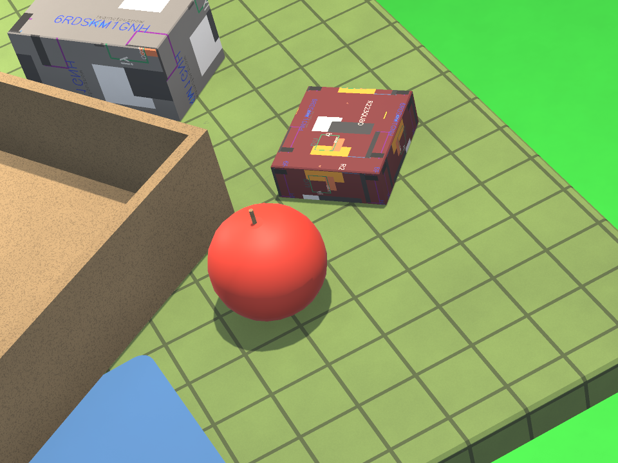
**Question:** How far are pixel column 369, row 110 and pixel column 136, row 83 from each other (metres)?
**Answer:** 0.174

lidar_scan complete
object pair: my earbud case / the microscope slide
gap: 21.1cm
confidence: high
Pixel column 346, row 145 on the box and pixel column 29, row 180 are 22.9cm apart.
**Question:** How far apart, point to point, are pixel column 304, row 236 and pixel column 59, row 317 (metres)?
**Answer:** 0.145

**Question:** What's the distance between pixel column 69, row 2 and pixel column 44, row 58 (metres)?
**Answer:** 0.045

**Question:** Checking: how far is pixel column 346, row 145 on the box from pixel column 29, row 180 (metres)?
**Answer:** 0.229

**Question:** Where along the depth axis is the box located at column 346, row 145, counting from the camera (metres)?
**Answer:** 0.943

